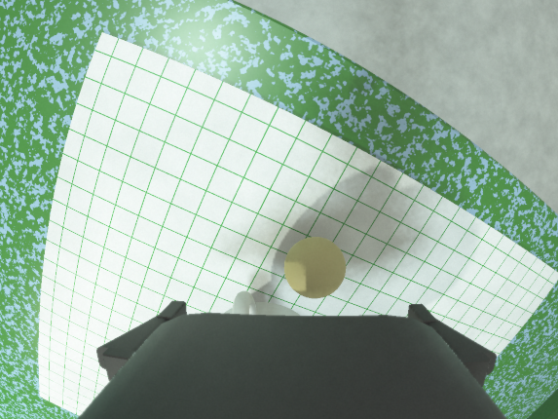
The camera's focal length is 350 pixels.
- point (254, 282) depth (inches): 10
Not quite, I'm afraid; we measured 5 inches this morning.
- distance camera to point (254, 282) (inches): 5
